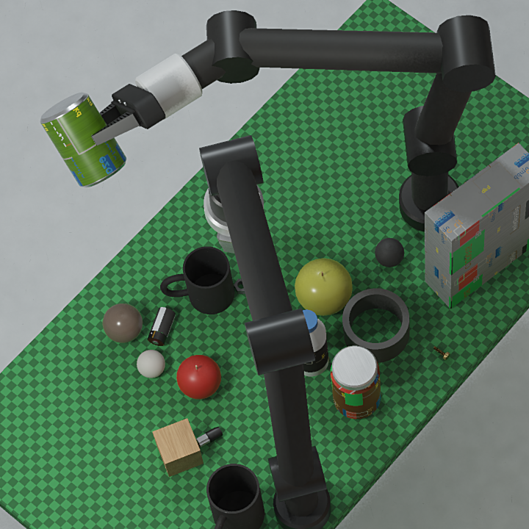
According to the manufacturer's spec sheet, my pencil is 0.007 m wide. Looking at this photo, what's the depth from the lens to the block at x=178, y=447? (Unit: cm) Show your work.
Actual span ~ 5.2 cm
Opposite edges: (160, 454), (195, 440)
Span in pixels = sqrt((195 - 160)**2 + (454 - 440)**2) = 38 px
Focal length ~ 2160 px
Distance = focal length * actual span / span in pixels = 2160 * 5.2 / 38 = 295.6 cm
